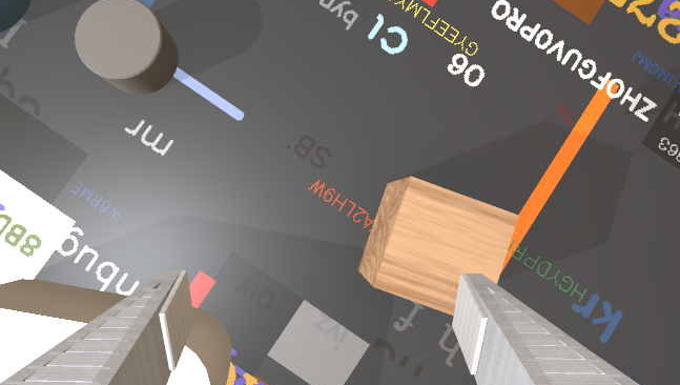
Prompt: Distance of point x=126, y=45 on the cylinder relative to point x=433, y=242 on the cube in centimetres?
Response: 16.8

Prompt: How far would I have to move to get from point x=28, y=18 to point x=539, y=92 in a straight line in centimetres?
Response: 28.4

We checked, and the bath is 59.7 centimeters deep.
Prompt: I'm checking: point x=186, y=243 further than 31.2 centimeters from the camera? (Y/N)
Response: N

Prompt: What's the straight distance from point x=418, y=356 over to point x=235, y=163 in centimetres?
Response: 14.2

